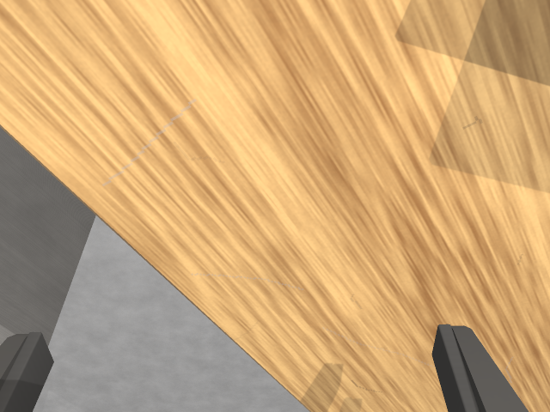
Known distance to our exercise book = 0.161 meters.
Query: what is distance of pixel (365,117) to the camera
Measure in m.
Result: The distance between the lens and pixel (365,117) is 0.102 meters.
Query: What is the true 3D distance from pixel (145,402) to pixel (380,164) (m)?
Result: Going straight from pixel (145,402) to pixel (380,164) covers 1.716 meters.
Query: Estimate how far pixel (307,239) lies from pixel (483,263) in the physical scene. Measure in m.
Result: The segment joining pixel (483,263) and pixel (307,239) has a length of 0.045 meters.
